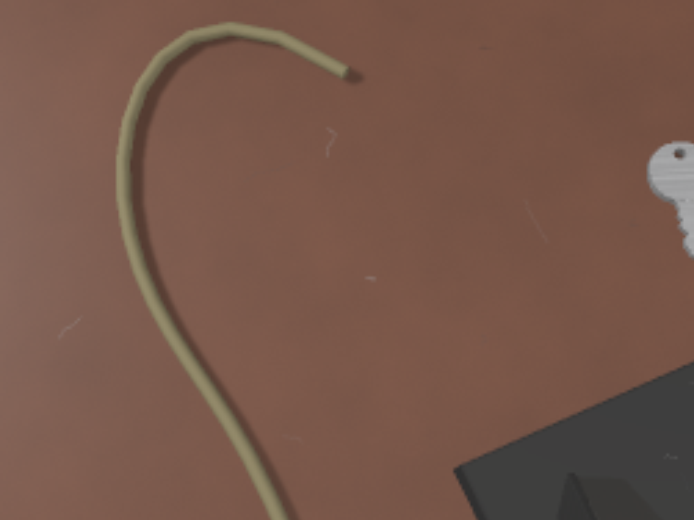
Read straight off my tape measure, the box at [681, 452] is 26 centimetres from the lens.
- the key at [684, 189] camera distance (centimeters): 30.1
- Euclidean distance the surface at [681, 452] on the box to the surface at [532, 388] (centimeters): 4.5
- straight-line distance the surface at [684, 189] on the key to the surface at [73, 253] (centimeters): 20.1
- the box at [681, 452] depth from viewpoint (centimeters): 26
